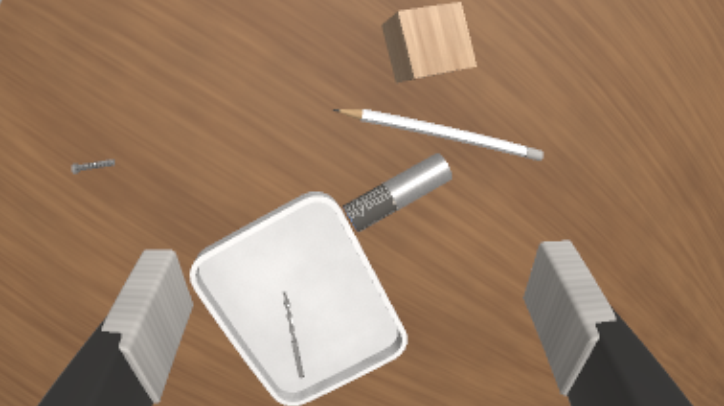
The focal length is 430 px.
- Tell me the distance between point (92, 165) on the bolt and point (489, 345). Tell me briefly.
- ~298 mm
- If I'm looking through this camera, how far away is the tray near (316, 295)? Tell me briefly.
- Its depth is about 261 mm.
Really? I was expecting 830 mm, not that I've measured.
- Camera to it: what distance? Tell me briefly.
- 261 mm from the camera.
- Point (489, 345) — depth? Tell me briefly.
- Estimated at 299 mm.
